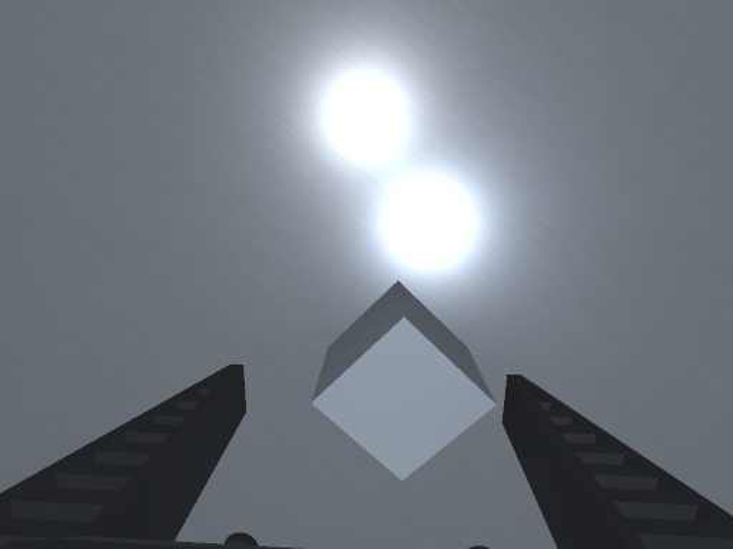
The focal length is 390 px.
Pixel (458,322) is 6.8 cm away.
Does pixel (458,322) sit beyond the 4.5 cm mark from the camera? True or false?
True.

